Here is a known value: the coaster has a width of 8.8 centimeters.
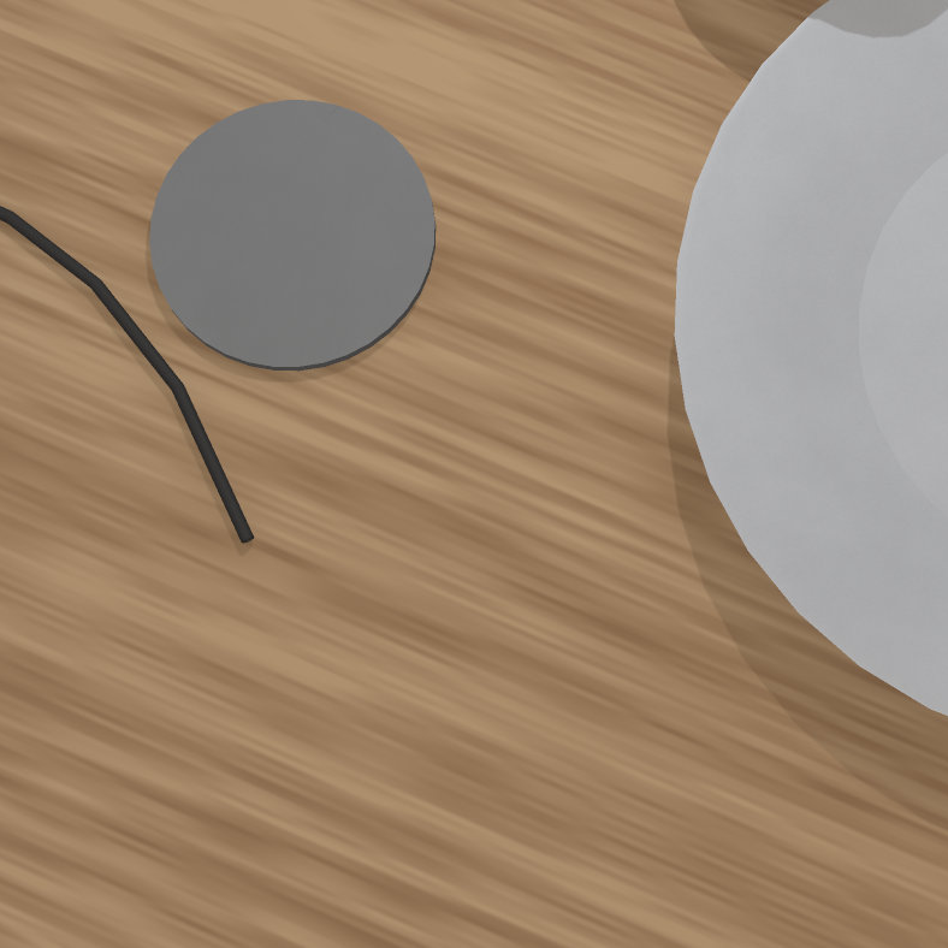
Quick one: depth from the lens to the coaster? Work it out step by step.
Real span: about 8.8 cm (your figure)
Edge pixels: (150, 235), (434, 235)
Apparent span = 434 - 150 = 284 px
Focal length: about 2490 px
Distance = focal length * real span / apparent span = 2490 * 8.8 / 284 = 77.2 cm
